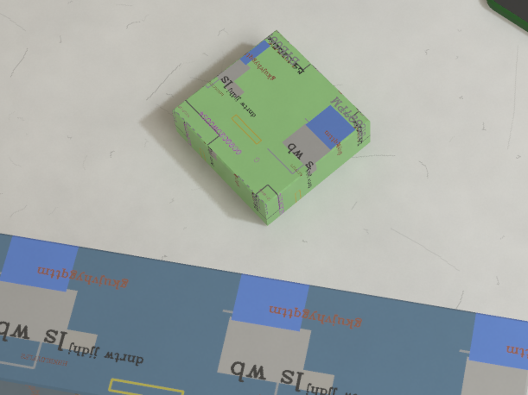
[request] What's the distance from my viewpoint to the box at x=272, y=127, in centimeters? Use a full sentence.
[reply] The depth at the box at x=272, y=127 is 94cm.
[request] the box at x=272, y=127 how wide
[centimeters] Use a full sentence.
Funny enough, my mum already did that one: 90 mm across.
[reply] Edge to edge, the box at x=272, y=127 spans 9cm.
